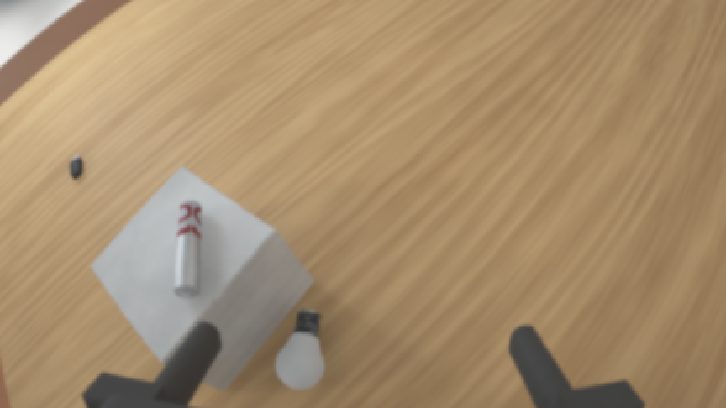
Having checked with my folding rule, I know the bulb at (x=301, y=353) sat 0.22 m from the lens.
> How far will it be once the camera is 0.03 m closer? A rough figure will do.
0.19 m
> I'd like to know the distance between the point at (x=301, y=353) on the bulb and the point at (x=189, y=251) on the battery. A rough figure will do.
Around 0.08 m
